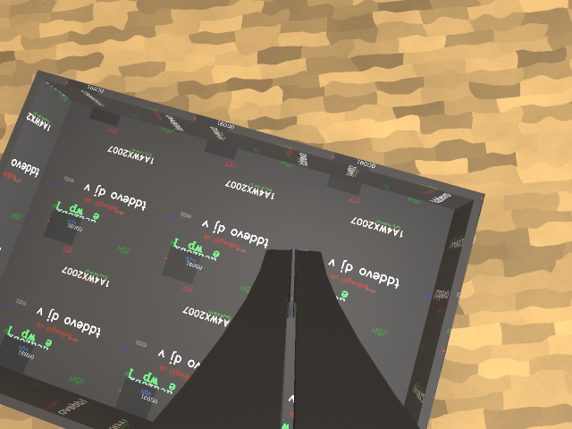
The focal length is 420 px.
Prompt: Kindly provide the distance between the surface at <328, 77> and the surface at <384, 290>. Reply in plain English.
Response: Roughly 5.3 inches.

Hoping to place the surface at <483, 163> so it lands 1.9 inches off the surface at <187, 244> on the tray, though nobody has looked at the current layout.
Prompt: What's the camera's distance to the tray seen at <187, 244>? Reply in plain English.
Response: 9.8 inches, roughly.

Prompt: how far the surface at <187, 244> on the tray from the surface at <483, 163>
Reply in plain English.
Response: They're about 7.2 inches apart.

